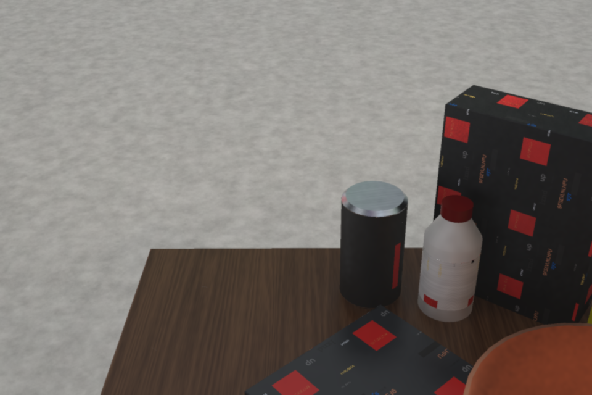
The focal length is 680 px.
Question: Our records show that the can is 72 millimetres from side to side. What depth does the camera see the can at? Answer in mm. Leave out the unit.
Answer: 749

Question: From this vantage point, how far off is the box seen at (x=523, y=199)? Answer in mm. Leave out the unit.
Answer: 723

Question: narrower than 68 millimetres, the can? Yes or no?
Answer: no

